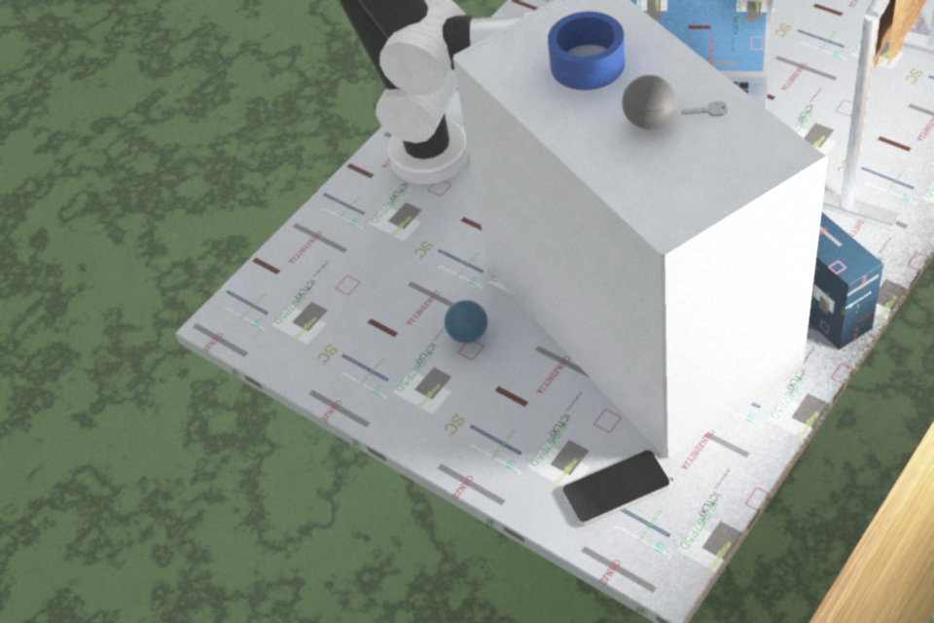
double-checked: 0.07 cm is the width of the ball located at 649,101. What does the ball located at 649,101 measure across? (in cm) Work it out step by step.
0.07 cm can't be right, so I'll go by the picture.
Depth ≈ 171.3 cm
Edges: (622, 102), (675, 102)
Size in pixels = 675 - 622 = 53 px
Focal length ≈ 1400 px
Physical size = depth * size in pixels / focal length = 171.3 * 53 / 1400 = 6.5 cm
